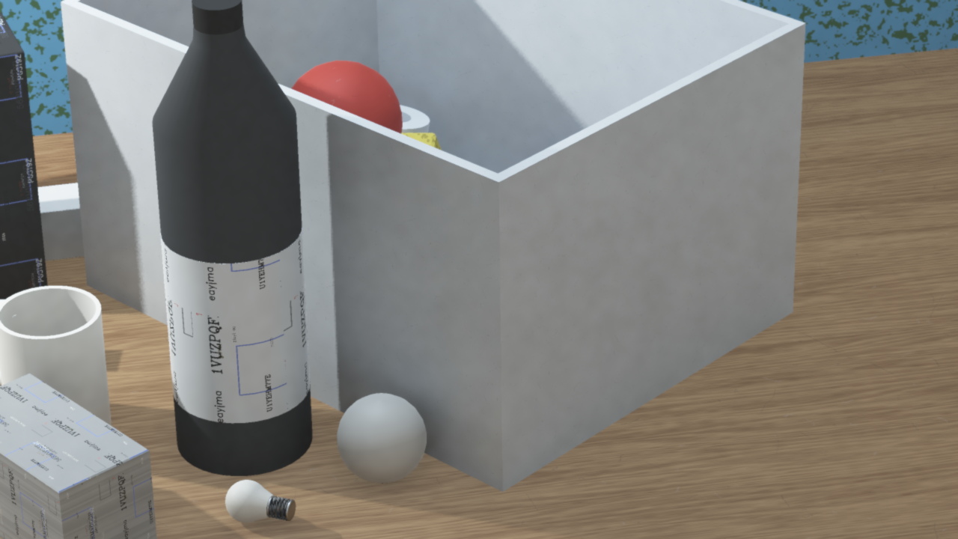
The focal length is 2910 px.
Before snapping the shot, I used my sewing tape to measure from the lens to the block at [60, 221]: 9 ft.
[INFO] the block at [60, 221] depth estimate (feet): 9
